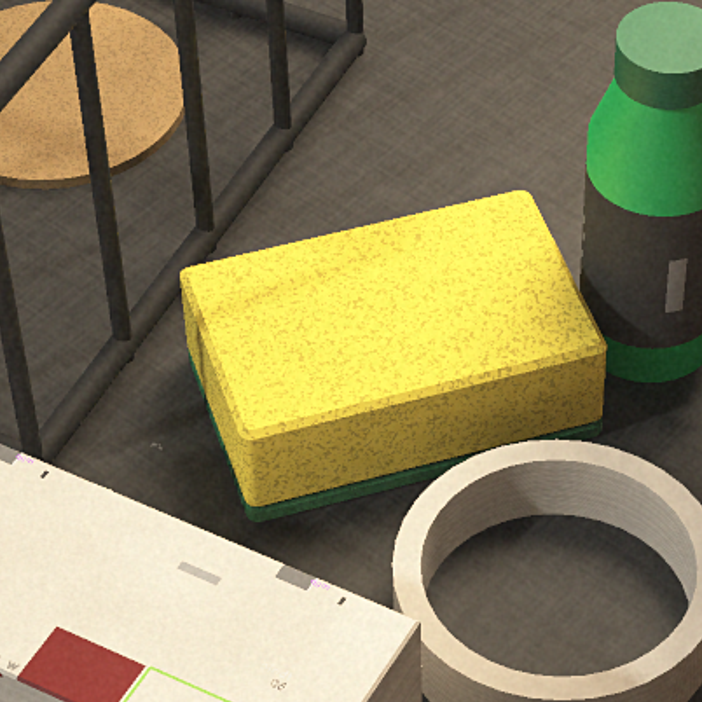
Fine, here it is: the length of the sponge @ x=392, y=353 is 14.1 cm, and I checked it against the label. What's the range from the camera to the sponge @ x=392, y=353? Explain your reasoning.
Physical span ≈ 14.1 cm (as stated)
Edge pixels: (204, 399), (583, 303)
Apparent span = sqrt((583 - 204)^2 + (399 - 303)^2) = 391 px
Focal length ≈ 2690 px
Distance = focal length * physical span / apparent span = 2690 * 14.1 / 391 = 97.0 cm
